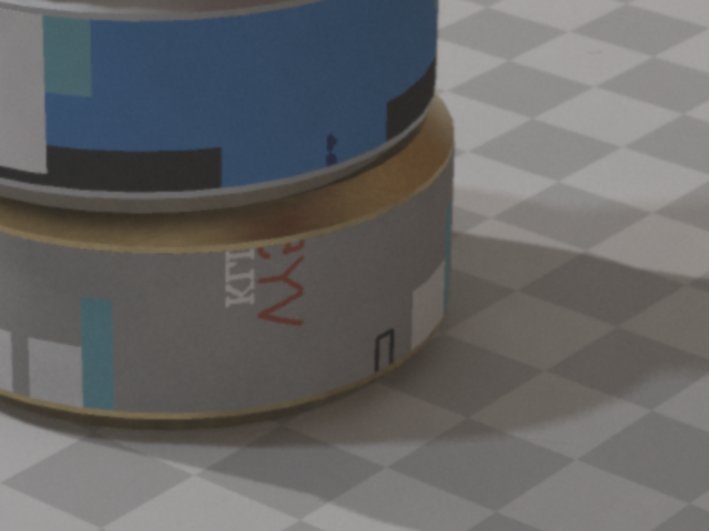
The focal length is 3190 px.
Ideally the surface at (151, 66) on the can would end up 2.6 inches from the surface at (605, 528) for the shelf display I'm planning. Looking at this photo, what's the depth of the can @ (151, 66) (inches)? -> 16.8 inches.
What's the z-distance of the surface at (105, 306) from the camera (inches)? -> 17.5 inches.
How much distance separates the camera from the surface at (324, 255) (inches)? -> 17.7 inches.
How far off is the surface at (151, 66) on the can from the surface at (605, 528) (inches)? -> 3.5 inches.
